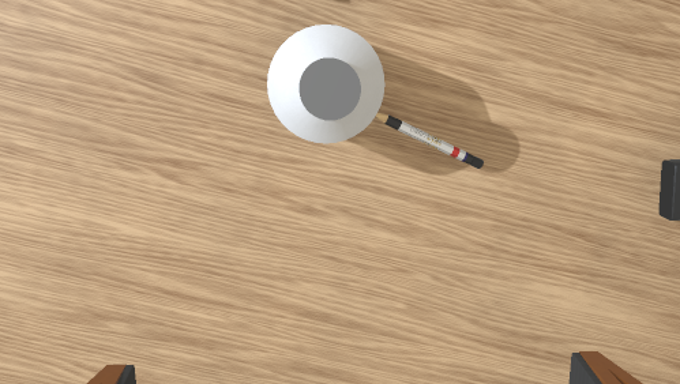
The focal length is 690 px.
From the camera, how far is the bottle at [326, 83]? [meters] Looks like 0.336 m.
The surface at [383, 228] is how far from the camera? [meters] Somewhere near 0.489 m.
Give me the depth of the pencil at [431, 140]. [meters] Roughly 0.472 m from the viewpoint.
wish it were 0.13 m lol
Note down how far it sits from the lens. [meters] It's roughly 0.472 m from the lens.
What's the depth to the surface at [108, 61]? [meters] Close to 0.454 m.
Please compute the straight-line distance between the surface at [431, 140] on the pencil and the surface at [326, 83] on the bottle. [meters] Just about 0.153 m.
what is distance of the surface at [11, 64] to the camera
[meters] I'd estimate 0.45 m.
